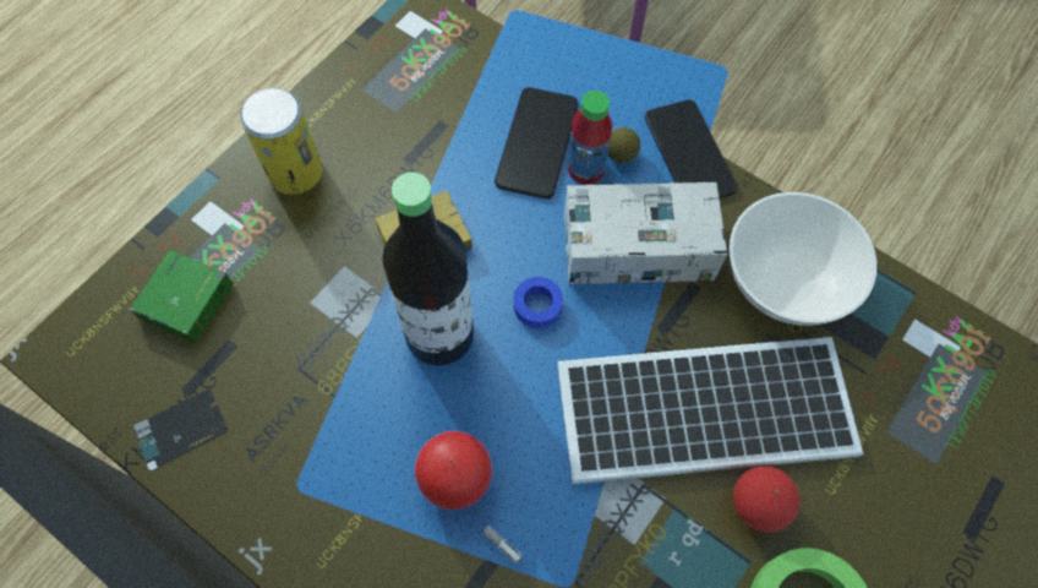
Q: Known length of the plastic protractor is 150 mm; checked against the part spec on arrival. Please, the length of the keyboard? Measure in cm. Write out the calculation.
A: Depth ≈ 89.9 cm
Edge pixels: (564, 423), (846, 395)
Size in pixels = √((846 − 564)² + (423 − 395)²) = 283 px
Focal length ≈ 860 px
Actual size = depth × size in pixels / focal length = 89.9 × 283 / 860 = 29.6 cm
